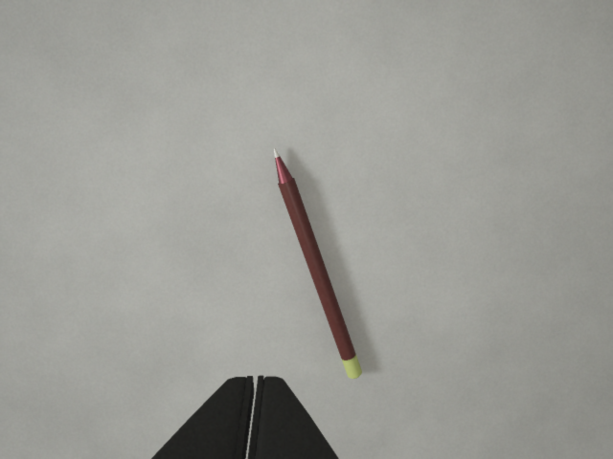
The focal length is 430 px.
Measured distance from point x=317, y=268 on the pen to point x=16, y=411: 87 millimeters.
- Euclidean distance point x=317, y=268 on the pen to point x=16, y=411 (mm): 87
